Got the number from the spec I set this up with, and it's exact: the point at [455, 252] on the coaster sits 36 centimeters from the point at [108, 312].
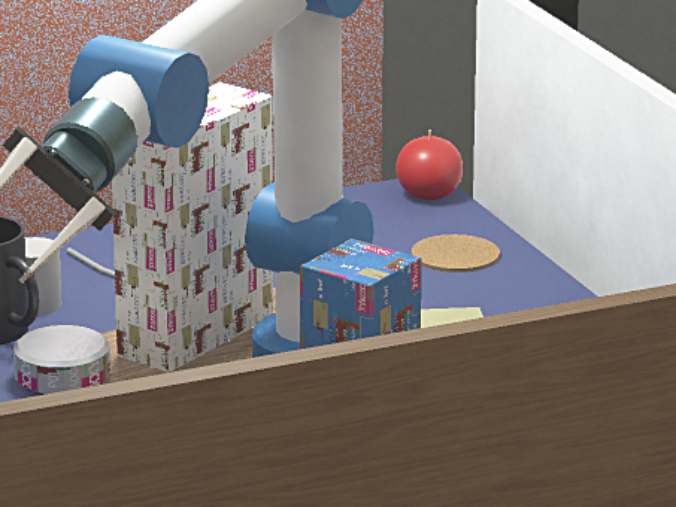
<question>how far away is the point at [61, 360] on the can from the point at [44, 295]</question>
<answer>approx. 18 centimeters</answer>
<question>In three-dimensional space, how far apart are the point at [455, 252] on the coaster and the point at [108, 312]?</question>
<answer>36 centimeters</answer>
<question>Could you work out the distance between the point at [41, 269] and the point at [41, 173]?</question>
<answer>approx. 46 centimeters</answer>
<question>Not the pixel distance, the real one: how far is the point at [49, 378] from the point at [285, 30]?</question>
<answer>approx. 38 centimeters</answer>
